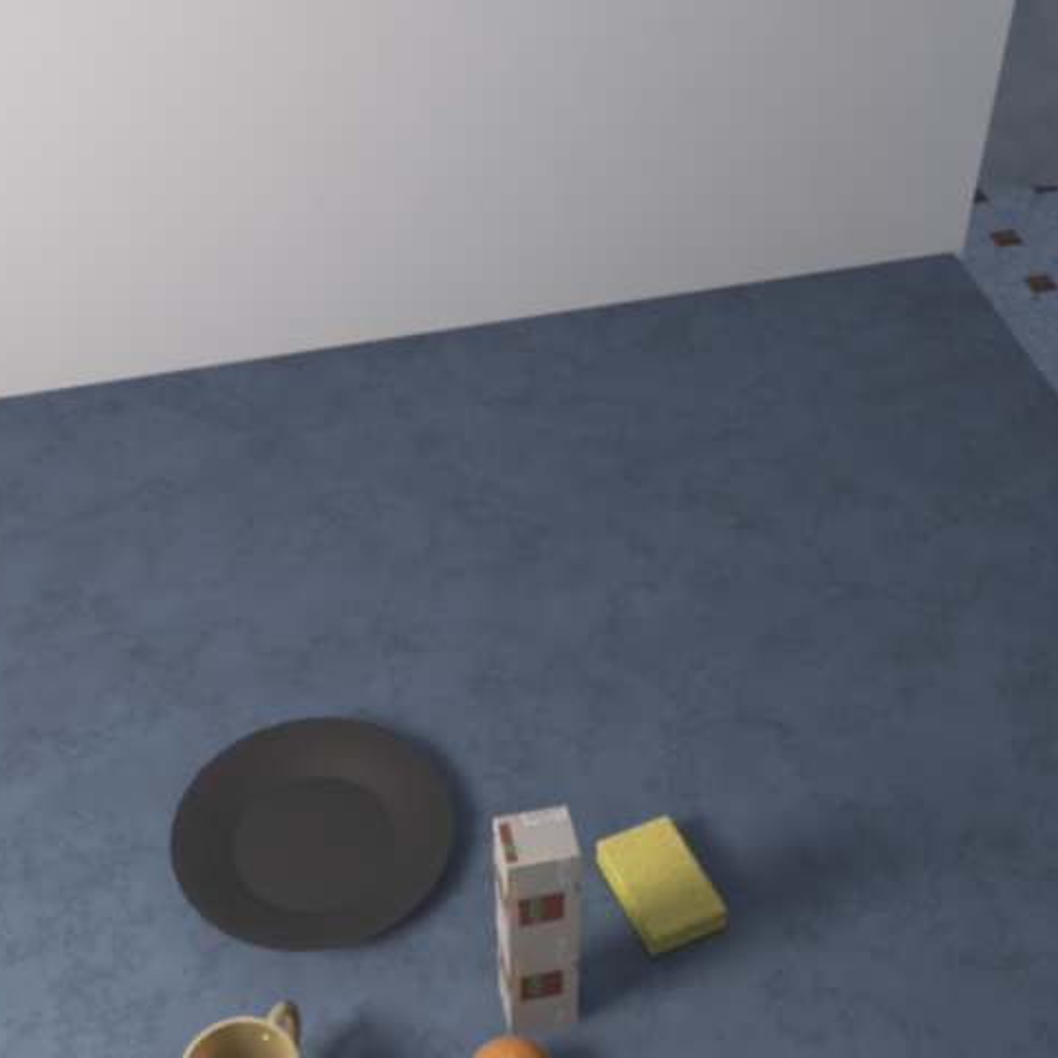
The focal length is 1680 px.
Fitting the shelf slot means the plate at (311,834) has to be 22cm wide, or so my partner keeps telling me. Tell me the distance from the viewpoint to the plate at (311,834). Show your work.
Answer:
True size ≈ 22.0 cm
Edge pixels: (170, 834), (452, 834)
Size in the image = 452 - 170 = 282 px
Depth = focal length · true size / size in the image = 1680 · 22.0 / 282 = 131.1 cm
